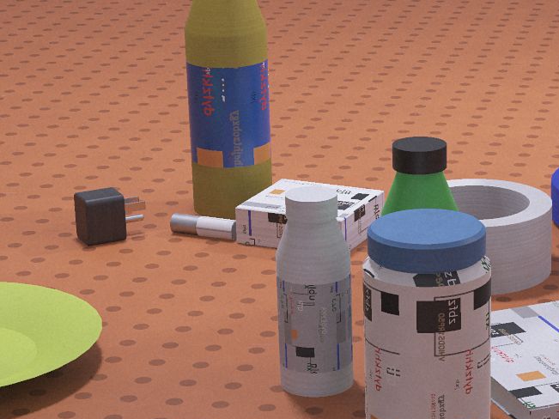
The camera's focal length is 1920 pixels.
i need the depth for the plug 1.365 m
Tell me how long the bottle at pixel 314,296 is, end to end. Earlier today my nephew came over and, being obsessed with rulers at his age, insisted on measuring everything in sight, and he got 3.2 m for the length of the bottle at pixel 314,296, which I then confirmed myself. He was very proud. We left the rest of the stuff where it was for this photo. About 0.122 m, going by the photo. Is 3.2 m a typo?
